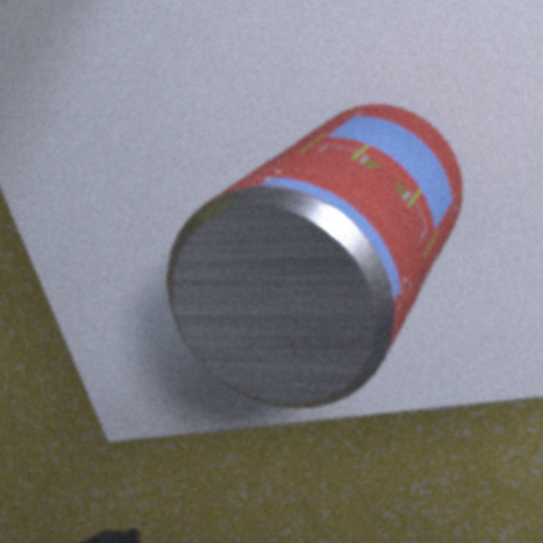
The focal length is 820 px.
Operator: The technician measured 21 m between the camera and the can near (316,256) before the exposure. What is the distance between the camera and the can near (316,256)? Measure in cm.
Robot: That 21 m doesn't fit this picture. I'd estimate 20.9 centimetres.
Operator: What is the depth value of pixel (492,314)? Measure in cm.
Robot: 32.7 centimetres
